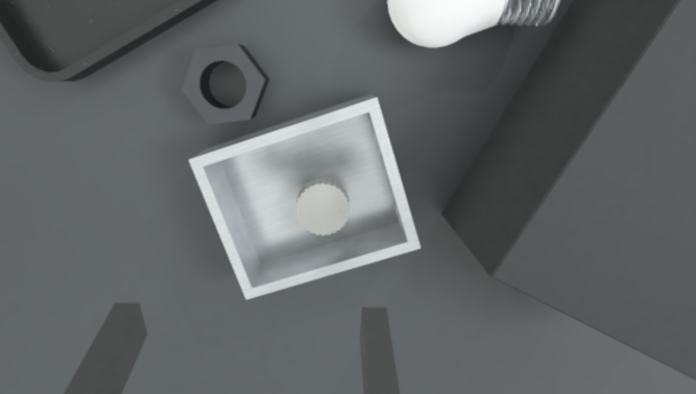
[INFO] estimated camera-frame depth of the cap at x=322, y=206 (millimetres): 260
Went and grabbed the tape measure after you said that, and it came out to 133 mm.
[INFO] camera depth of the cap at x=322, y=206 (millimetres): 133
